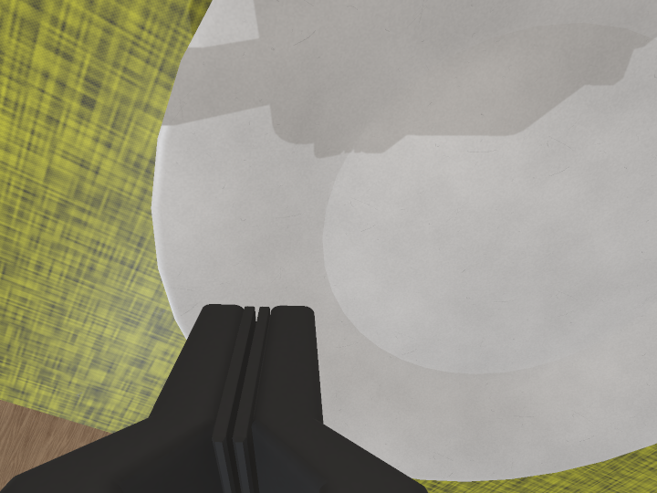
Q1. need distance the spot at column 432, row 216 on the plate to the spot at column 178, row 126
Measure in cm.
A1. 8.7

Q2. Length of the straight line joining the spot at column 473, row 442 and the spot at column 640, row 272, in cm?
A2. 10.3

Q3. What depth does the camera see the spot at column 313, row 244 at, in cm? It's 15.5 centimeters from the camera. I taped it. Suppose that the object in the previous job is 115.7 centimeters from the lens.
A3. 15.5

